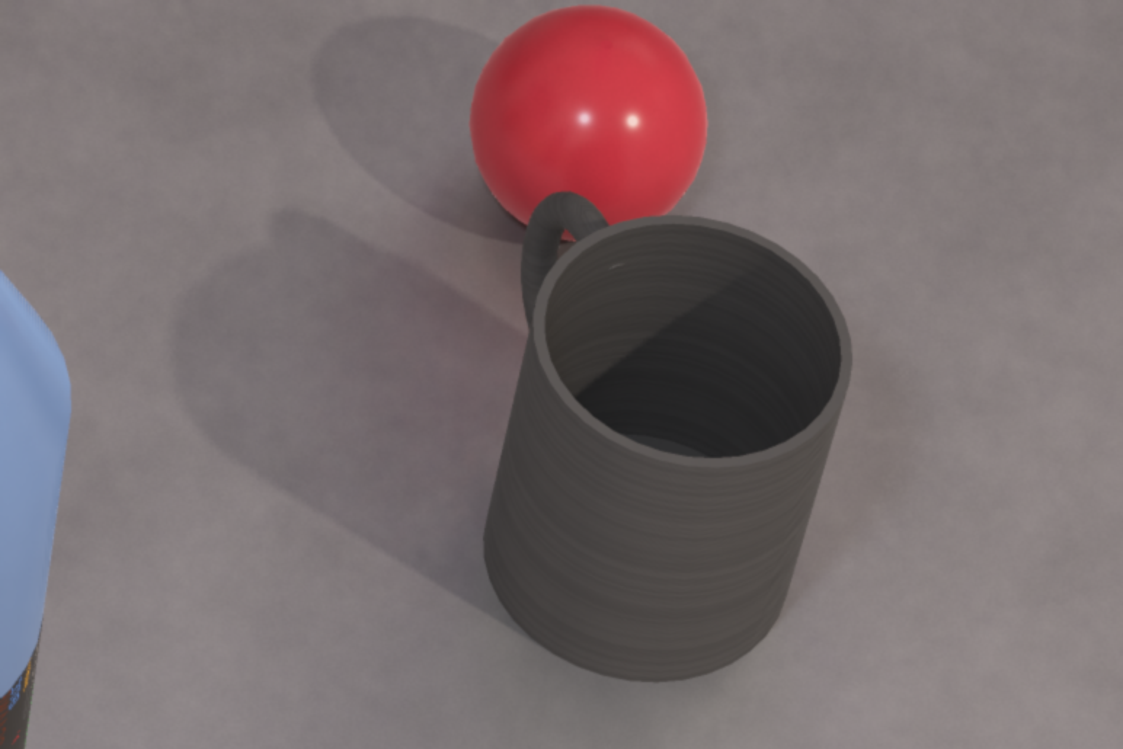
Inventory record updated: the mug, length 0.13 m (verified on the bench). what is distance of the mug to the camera about 1.75 m
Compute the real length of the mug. 0.13 m
